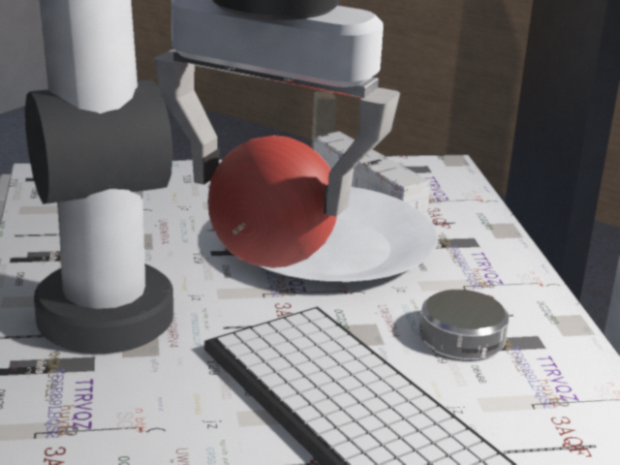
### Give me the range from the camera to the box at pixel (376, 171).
About 1.322 m.

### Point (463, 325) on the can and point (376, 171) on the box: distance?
Around 0.355 m.

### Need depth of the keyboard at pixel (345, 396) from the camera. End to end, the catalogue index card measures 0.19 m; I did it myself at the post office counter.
About 0.931 m from the camera.

